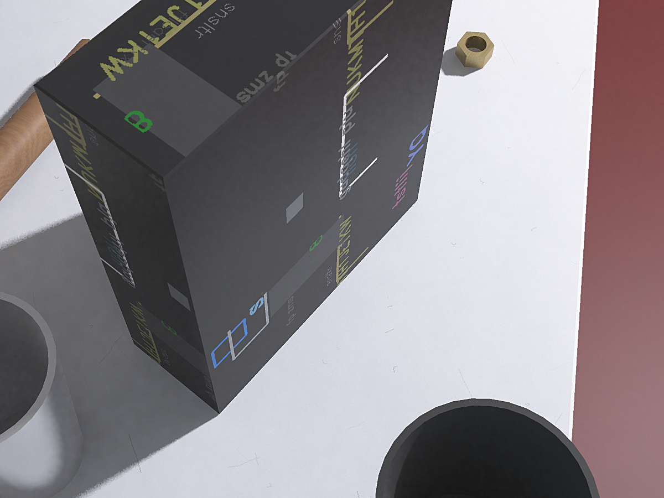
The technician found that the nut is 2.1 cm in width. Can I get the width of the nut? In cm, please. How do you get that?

True span ≈ 2.1 cm (your figure)
No estimate is needed, so the answer is 2.1 cm.
